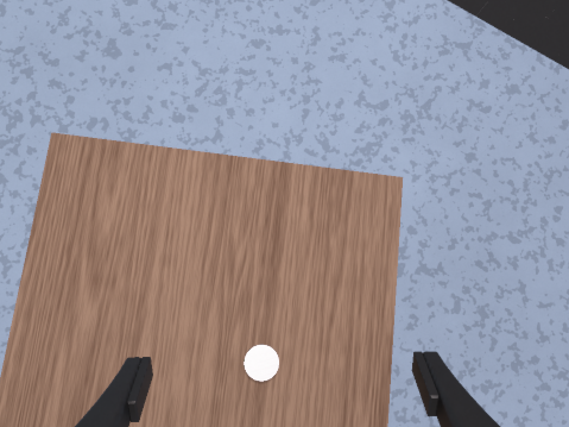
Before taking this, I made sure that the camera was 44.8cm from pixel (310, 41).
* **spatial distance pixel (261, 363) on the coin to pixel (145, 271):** 10.8cm
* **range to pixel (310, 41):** 44.8cm
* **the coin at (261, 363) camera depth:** 39.3cm
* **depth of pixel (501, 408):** 40.5cm
